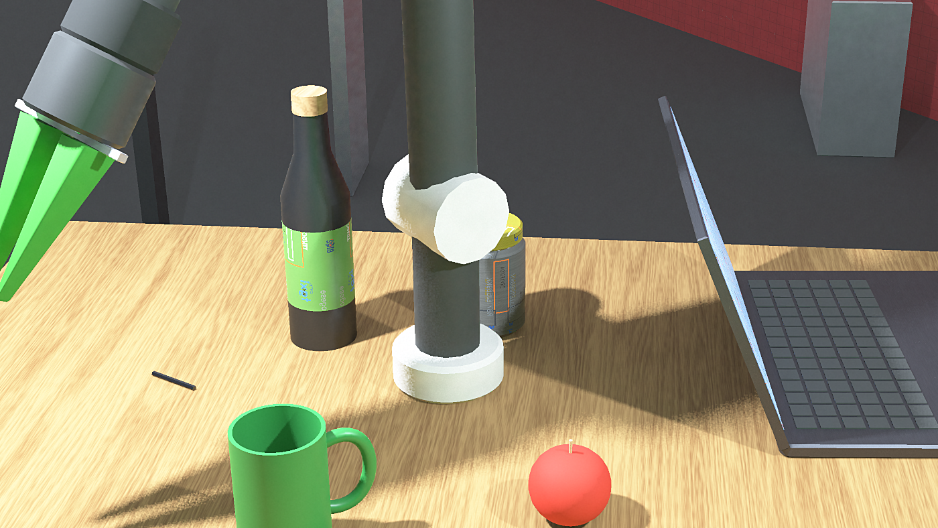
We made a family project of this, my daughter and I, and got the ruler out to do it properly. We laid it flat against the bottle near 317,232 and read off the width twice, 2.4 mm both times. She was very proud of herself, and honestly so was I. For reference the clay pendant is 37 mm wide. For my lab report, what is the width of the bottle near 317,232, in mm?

That 2.4 mm doesn't fit this picture. I'd estimate 58 mm.

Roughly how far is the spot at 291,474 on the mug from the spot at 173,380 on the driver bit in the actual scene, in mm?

304 mm

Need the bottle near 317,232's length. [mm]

236 mm

